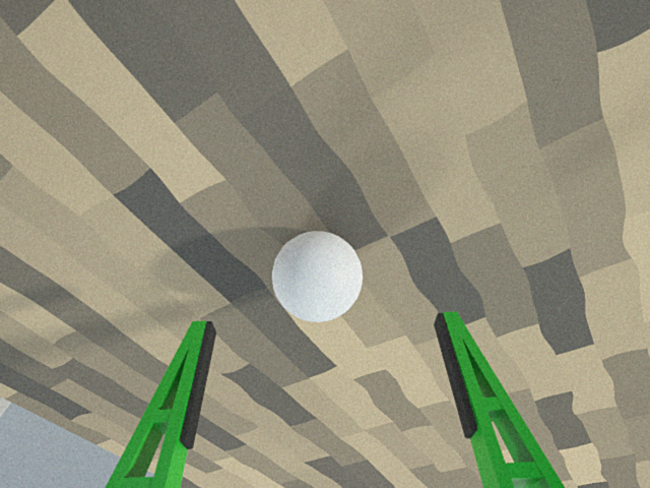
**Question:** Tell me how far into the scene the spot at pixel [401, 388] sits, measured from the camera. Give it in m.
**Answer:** The camera is 0.192 m from the spot at pixel [401, 388].

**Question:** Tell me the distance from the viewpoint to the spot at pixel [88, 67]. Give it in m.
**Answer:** It's 0.103 m away.

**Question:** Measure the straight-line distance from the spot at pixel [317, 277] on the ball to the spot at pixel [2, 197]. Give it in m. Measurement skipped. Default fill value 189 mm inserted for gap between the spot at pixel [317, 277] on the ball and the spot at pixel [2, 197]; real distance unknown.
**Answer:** That's roughly 0.114 m.

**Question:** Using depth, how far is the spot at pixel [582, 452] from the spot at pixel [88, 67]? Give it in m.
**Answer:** Estimated: 0.311 m.

